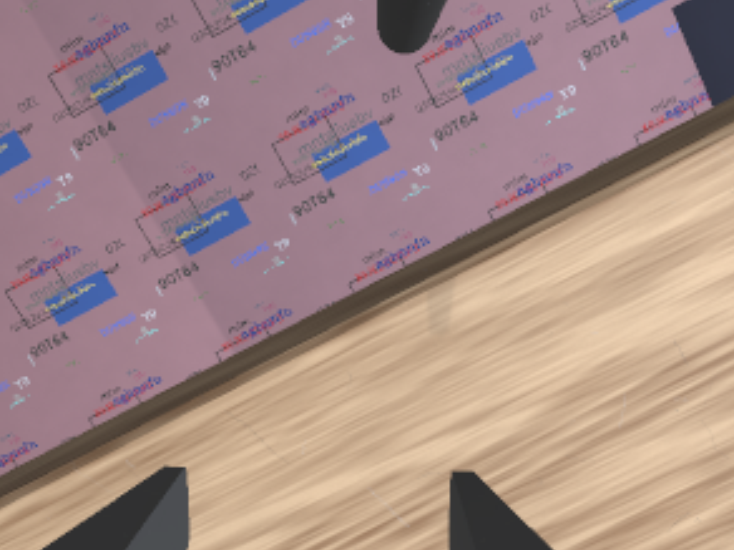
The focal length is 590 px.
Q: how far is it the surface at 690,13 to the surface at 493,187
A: Just about 0.393 metres.
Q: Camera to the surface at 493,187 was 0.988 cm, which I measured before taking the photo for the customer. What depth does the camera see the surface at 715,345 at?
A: Depth: 0.137 metres.
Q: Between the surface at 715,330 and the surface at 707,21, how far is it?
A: About 0.924 metres apart.
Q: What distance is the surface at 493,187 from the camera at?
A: It looks closer to 0.988 metres, so I'd double-check that 0.988 cm.
